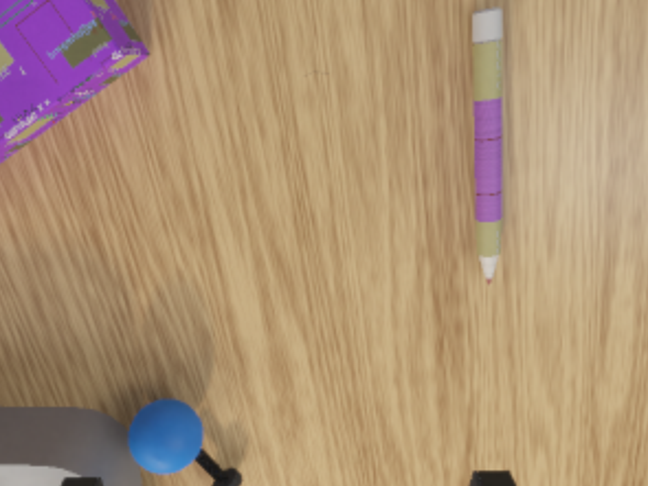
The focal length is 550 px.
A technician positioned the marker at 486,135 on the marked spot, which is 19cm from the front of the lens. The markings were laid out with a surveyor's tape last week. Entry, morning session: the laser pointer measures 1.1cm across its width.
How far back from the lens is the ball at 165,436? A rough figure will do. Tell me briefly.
The range from the camera to the ball at 165,436 is 20cm.
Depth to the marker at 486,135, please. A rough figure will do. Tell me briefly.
The marker at 486,135 has a depth from the camera of 19cm.
